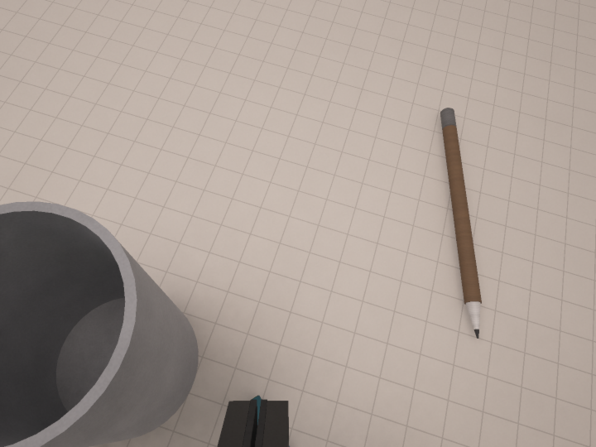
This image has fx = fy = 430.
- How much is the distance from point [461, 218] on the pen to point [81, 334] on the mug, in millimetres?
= 203
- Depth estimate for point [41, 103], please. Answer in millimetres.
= 263
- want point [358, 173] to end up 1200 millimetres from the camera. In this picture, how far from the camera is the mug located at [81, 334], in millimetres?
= 206
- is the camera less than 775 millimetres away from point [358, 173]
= Yes.
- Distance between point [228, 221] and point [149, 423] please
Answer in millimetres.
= 107
